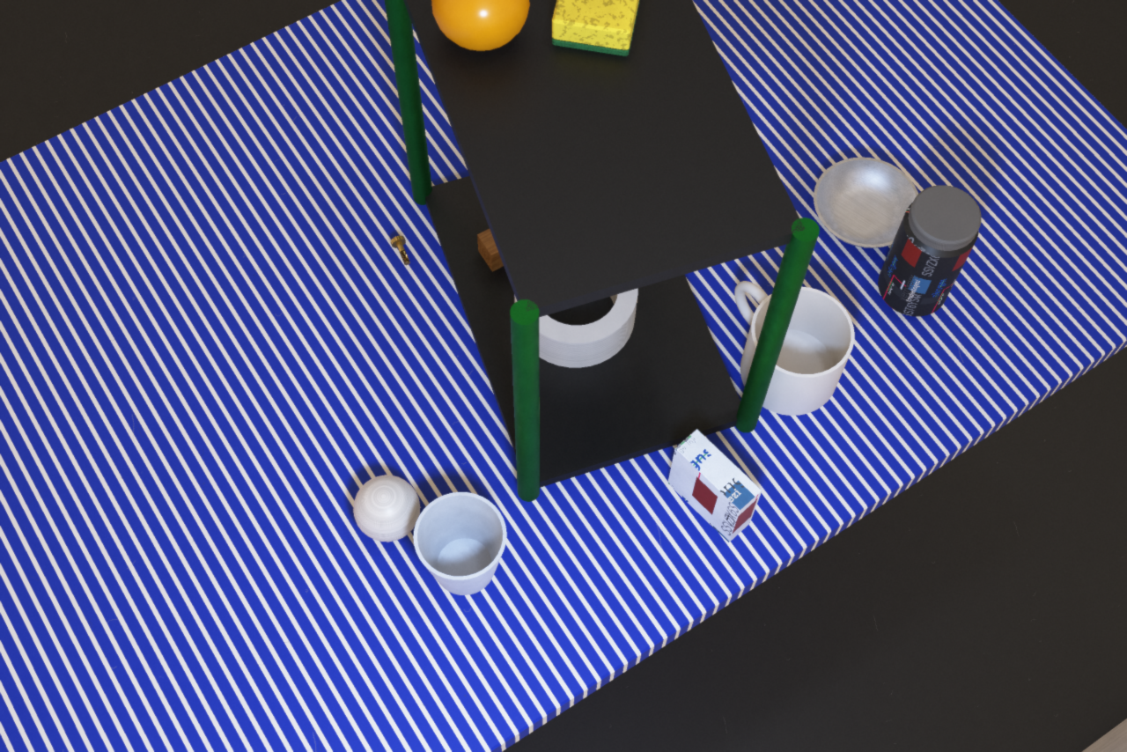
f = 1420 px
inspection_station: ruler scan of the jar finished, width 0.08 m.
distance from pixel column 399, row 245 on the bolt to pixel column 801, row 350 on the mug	0.5 m
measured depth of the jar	1.57 m
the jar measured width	0.08 m
